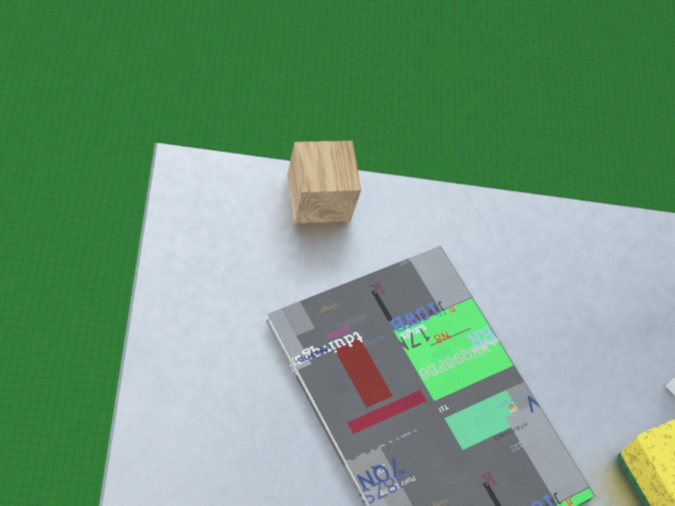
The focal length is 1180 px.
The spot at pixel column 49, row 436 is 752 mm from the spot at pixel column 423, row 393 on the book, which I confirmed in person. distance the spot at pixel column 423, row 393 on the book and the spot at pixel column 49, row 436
752 mm
